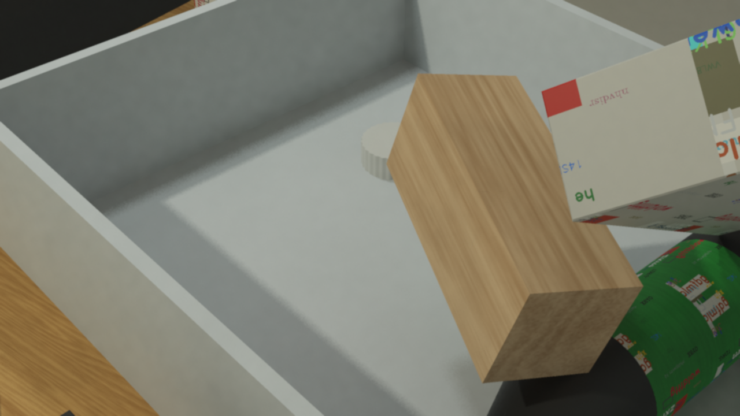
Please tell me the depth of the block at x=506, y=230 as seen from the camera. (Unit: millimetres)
510
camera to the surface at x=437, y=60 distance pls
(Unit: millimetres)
914
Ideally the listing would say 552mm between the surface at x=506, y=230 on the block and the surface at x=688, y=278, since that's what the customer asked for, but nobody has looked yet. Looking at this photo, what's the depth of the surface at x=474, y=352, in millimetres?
534
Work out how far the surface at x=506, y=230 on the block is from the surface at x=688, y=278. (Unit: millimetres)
155
